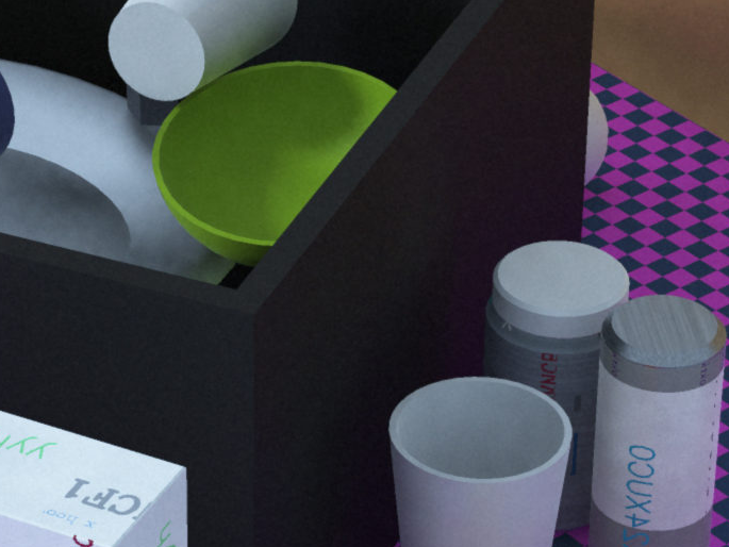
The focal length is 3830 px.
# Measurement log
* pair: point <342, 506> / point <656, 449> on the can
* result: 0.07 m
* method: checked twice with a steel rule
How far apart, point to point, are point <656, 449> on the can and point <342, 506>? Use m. 0.07 m.
